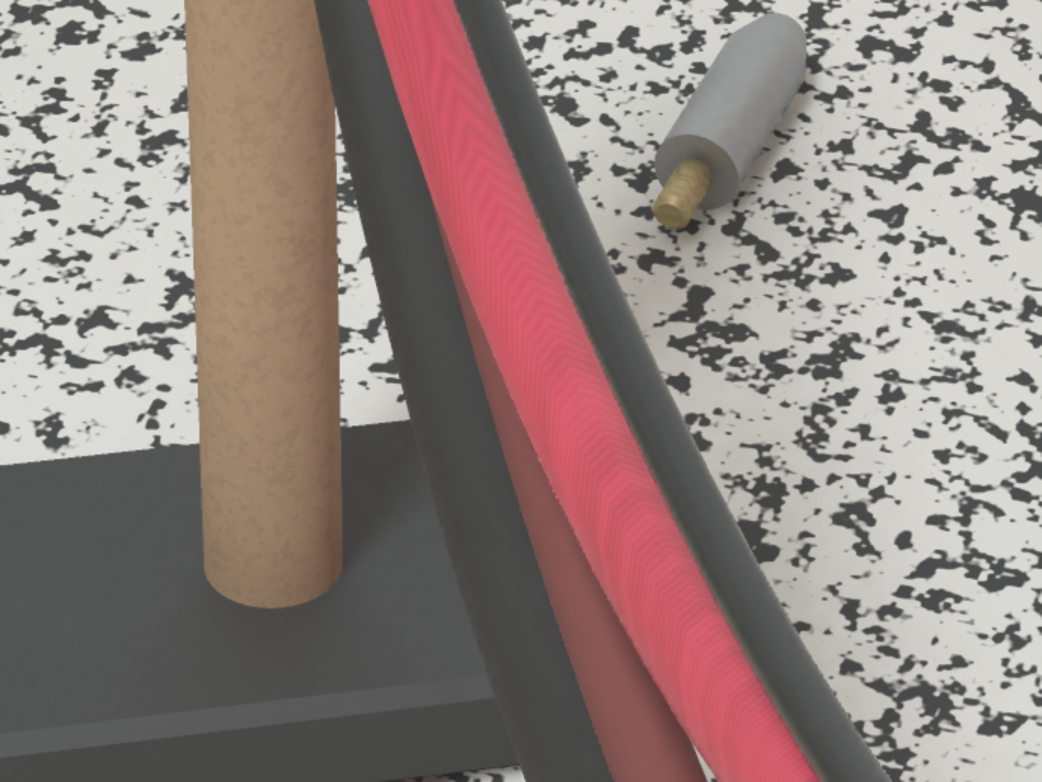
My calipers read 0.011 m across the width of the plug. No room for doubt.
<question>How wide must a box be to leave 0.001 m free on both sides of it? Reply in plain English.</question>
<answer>It works out to 0.013 m.</answer>
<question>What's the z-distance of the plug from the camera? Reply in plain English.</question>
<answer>The depth is 0.715 m.</answer>
